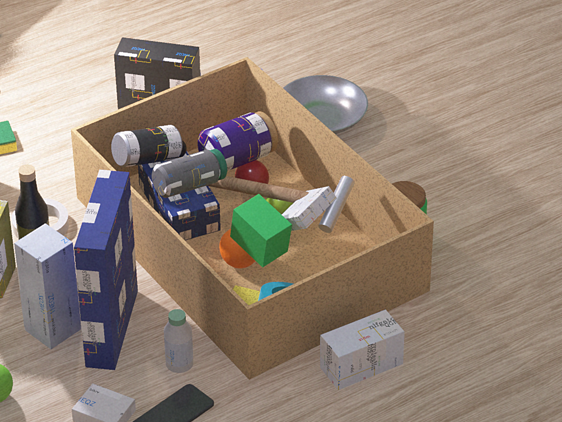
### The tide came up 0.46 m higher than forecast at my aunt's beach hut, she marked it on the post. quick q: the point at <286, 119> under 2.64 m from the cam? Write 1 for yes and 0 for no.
0

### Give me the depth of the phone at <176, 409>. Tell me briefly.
3.55 m from the camera.

